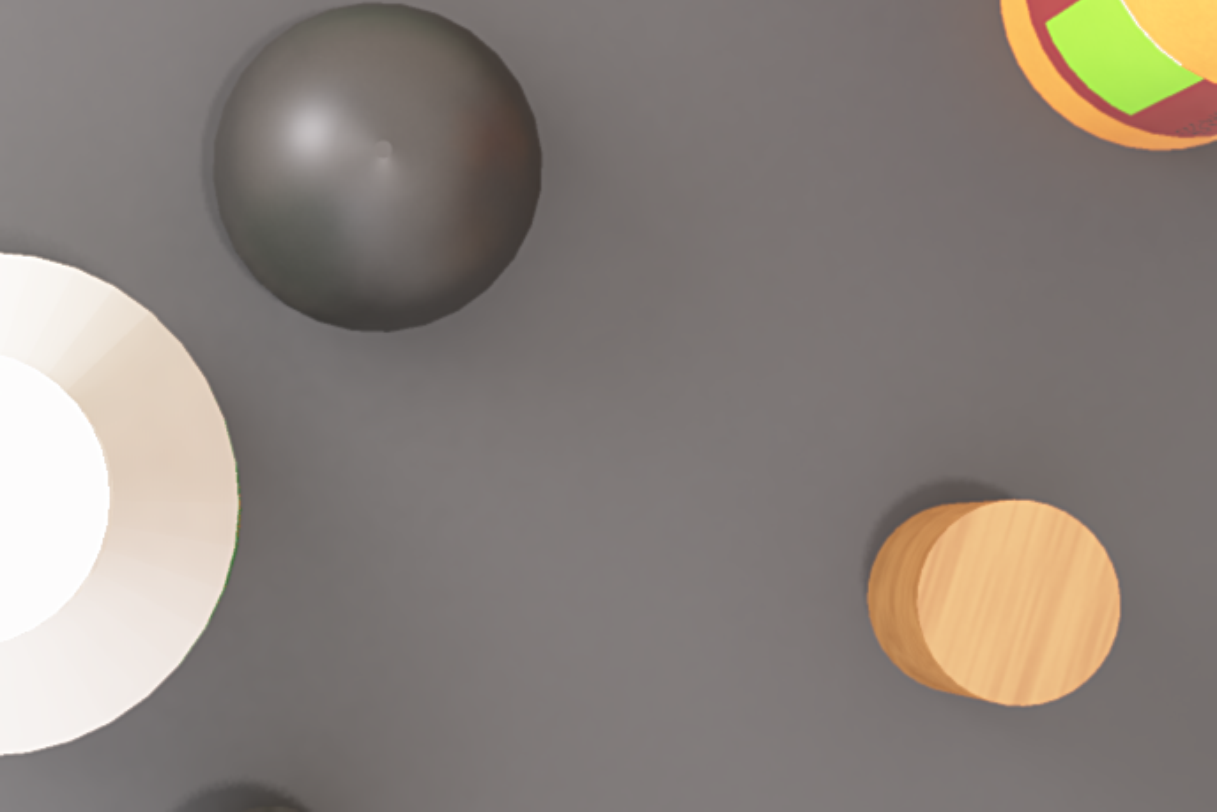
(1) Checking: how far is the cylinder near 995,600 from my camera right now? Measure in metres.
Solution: Around 0.448 metres.
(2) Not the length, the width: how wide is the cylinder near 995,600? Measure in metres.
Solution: Around 0.025 metres.
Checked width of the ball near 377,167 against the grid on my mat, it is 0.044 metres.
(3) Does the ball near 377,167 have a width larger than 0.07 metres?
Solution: No.
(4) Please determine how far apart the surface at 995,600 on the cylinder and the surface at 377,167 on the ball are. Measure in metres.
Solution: Around 0.1 metres.
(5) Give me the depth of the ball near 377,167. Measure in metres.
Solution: Around 0.472 metres.
